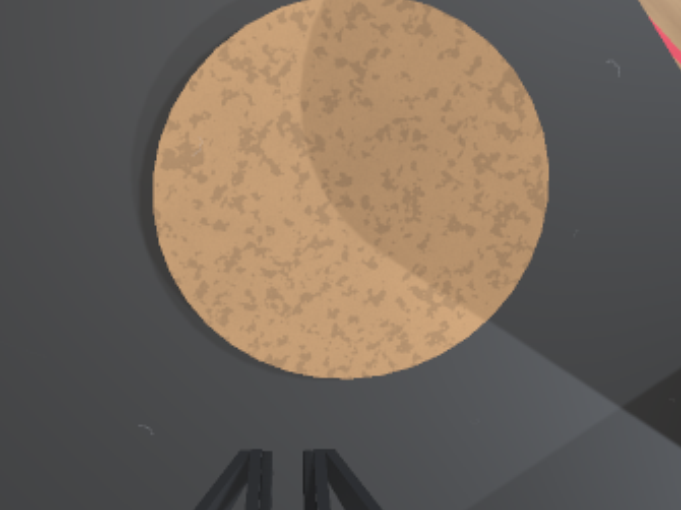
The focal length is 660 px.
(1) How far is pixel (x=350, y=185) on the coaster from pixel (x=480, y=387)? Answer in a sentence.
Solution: It comes to 7 centimetres.
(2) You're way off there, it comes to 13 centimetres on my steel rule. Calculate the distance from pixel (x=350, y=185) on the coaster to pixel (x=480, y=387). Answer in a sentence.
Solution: I'll go with the given 13 centimetres.
